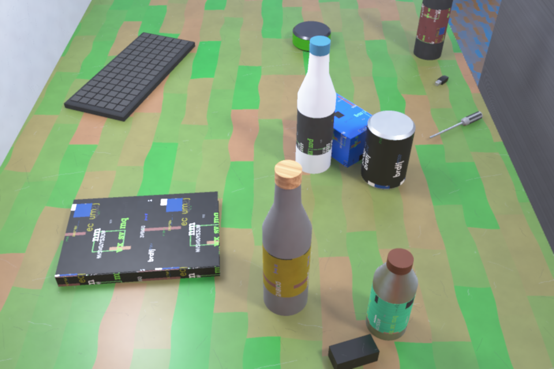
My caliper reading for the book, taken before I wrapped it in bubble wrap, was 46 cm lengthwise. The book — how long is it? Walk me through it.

Real span ≈ 46.0 cm (your figure)
There's nothing to calculate: the length is 46.0 cm.
